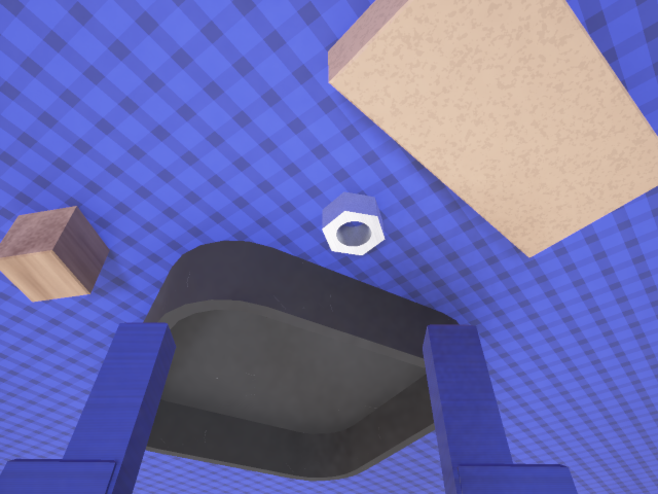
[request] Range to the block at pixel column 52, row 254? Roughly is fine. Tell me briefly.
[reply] It's roughly 8in from the lens.
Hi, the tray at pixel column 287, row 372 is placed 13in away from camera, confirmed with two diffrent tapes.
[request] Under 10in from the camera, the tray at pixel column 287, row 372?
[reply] No.
